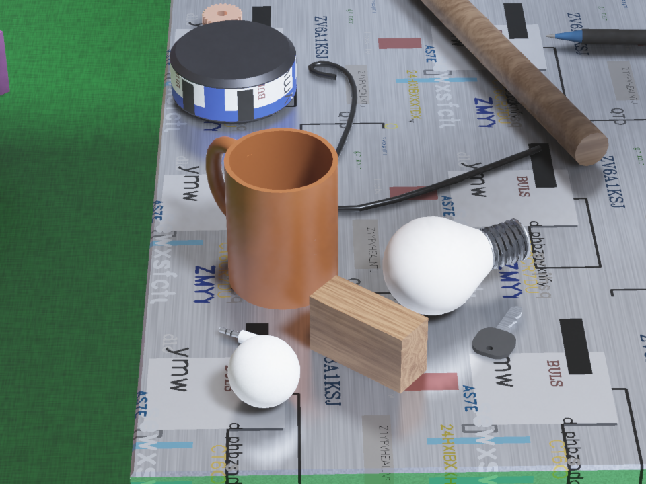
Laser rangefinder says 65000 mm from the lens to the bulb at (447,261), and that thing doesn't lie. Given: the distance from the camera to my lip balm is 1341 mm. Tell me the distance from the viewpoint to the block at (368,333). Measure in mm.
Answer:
1113 mm
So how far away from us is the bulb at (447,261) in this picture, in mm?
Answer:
Roughly 1140 mm. The 65000 mm figure must have the wrong number or unit.
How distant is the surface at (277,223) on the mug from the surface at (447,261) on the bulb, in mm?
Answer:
99 mm
